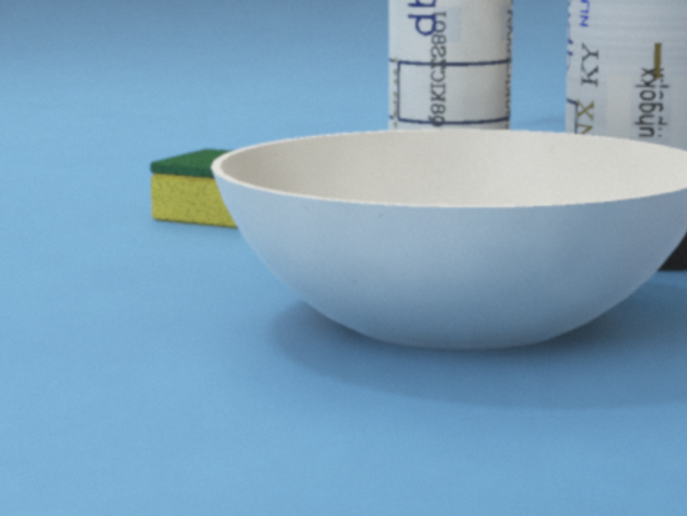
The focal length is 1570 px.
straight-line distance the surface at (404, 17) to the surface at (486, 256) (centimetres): 26
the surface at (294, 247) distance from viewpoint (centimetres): 54
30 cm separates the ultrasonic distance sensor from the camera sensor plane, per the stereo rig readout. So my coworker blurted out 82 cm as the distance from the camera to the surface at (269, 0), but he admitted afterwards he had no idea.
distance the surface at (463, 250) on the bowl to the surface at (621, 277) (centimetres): 7
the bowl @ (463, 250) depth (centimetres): 51
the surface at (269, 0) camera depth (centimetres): 295
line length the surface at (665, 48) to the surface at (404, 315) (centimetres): 20
